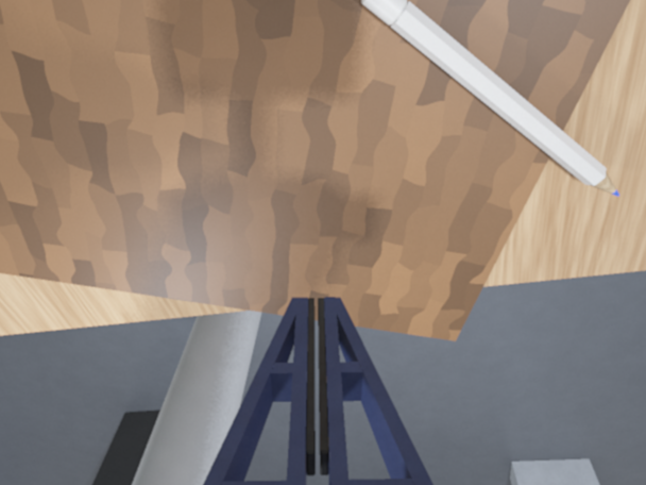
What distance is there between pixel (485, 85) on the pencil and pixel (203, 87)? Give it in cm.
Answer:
roughly 11.2 centimeters
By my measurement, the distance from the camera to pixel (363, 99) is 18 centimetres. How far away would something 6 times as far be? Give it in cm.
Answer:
108 centimeters
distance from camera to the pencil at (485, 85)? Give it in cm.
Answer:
roughly 16.5 centimeters
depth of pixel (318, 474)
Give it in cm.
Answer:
roughly 199.3 centimeters
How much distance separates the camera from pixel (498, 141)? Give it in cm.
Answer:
roughly 18.7 centimeters
